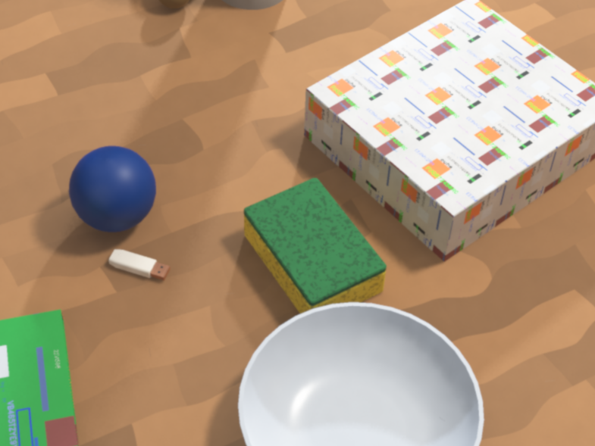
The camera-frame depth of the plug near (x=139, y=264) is 88.5 cm.
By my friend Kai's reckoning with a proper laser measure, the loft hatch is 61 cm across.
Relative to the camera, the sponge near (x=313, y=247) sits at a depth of 86.8 cm.
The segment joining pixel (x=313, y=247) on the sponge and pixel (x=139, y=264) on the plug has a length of 14 cm.
